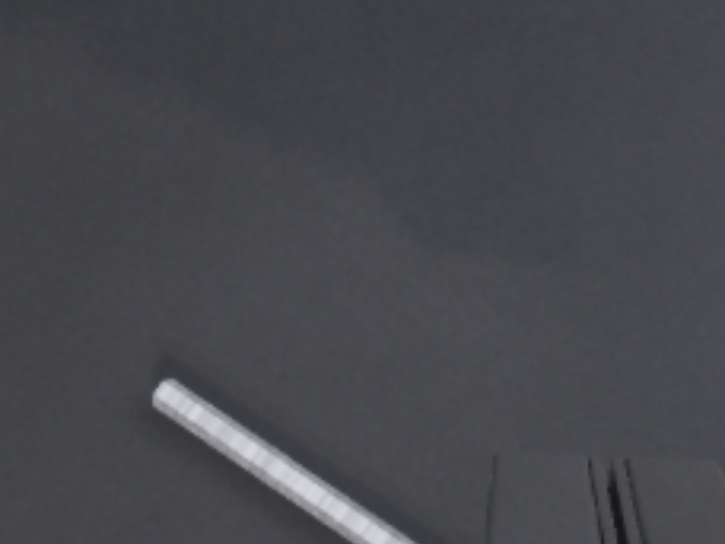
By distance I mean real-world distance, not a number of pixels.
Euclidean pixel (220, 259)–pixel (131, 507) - 0.033 m
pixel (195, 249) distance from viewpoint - 0.171 m
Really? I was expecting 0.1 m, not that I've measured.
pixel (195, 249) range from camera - 0.171 m
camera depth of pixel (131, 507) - 0.16 m
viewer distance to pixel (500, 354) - 0.161 m
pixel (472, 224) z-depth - 0.168 m
